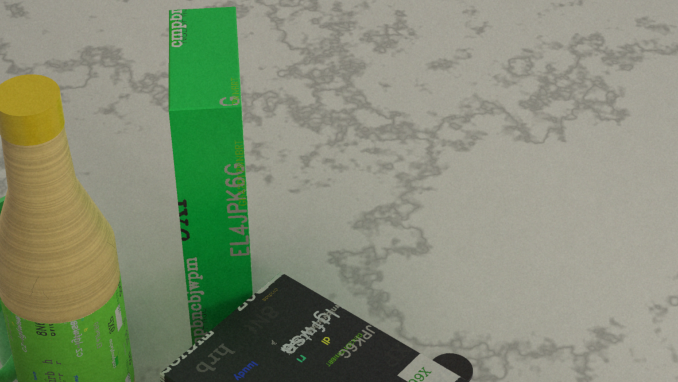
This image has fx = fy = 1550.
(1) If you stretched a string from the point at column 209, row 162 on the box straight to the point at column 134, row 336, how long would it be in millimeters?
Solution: 162 millimeters
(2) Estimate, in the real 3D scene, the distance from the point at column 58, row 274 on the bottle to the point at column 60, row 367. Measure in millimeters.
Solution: 61 millimeters
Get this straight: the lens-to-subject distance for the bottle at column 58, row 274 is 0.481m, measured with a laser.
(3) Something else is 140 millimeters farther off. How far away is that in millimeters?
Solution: 621 millimeters
